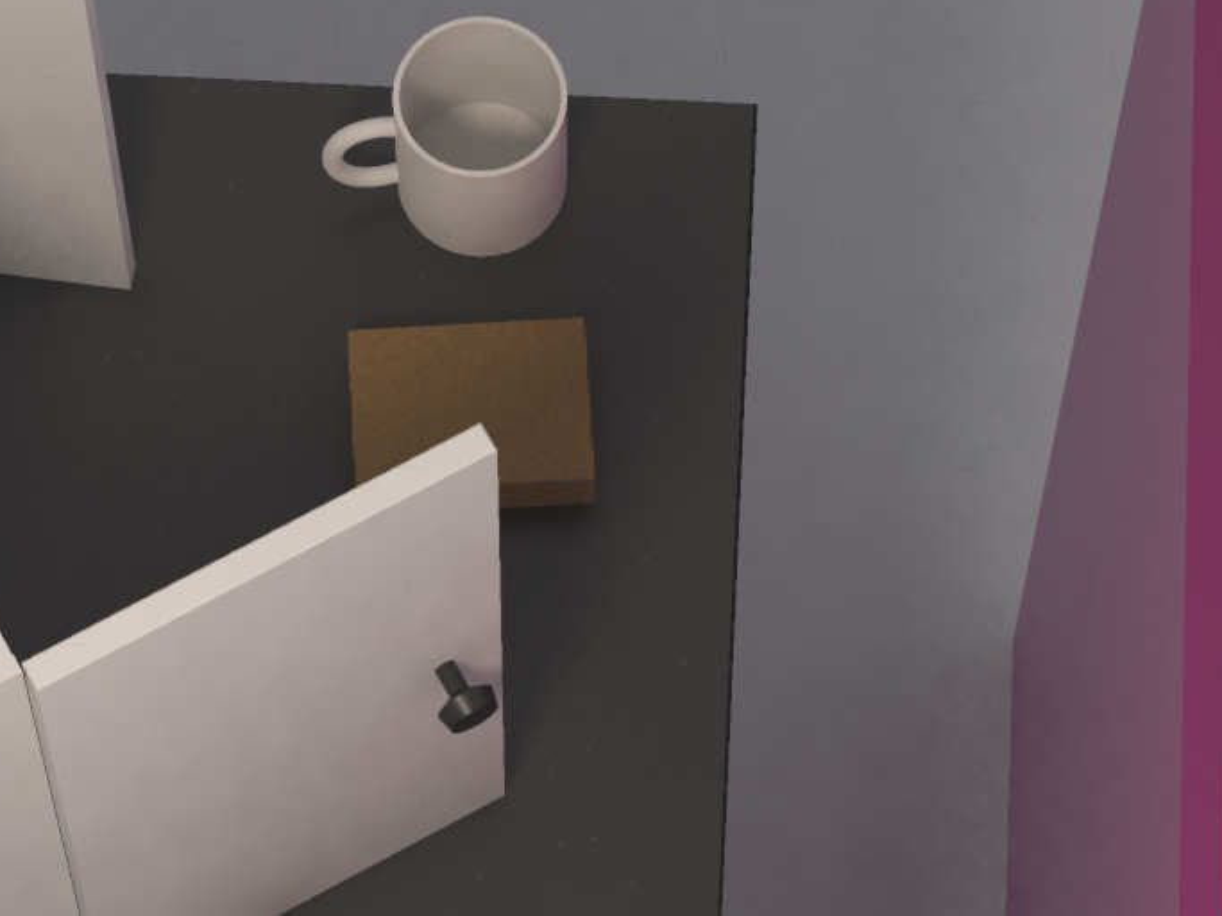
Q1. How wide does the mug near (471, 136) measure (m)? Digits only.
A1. 0.11

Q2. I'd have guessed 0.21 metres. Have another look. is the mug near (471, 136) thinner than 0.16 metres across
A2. yep

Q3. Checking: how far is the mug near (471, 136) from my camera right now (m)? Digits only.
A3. 3.31

